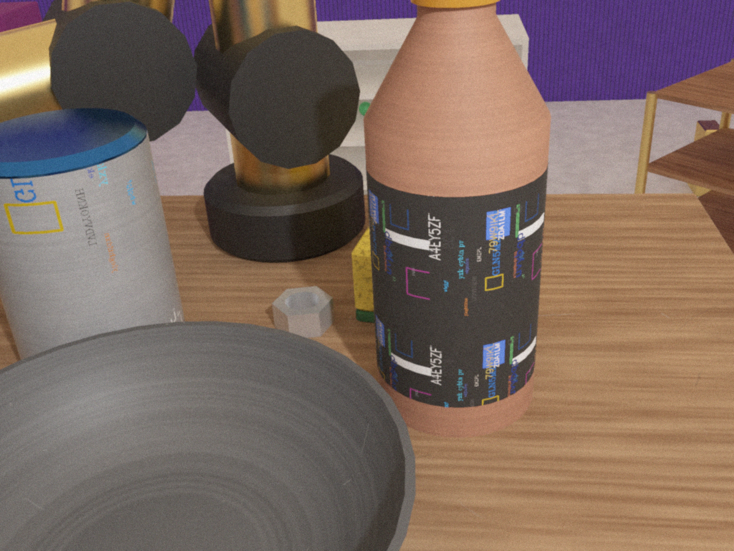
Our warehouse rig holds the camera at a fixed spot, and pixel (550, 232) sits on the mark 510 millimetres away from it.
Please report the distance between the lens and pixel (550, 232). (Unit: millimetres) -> 510 mm
